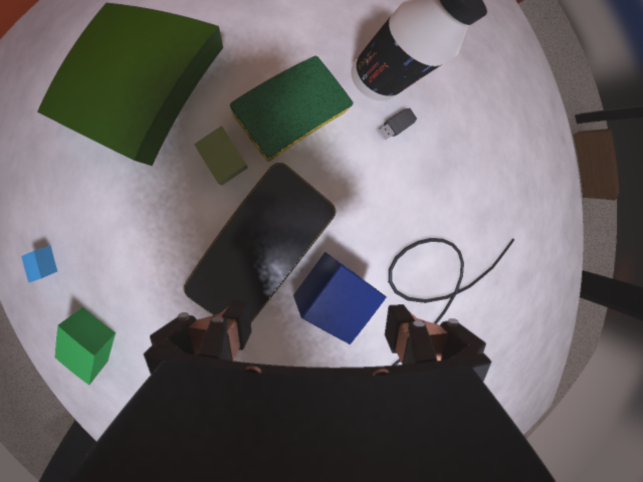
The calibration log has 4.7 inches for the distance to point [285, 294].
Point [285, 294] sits 4.7 inches from the camera.
